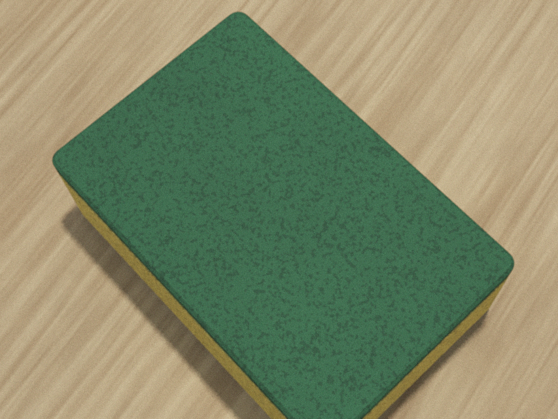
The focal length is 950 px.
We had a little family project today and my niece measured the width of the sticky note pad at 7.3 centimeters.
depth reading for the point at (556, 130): 30.4 centimeters.
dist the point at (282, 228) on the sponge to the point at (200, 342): 5 centimeters.
